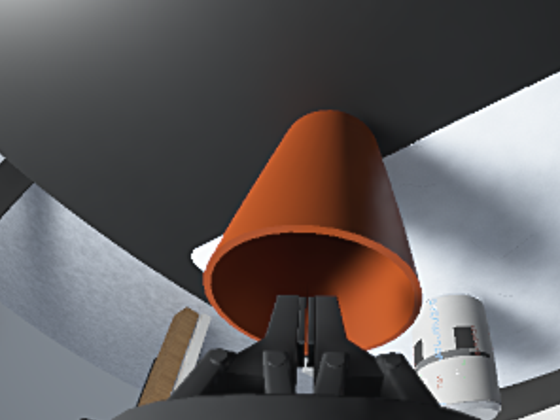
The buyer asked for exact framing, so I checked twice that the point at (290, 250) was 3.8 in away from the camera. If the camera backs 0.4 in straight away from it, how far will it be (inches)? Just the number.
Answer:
4.2
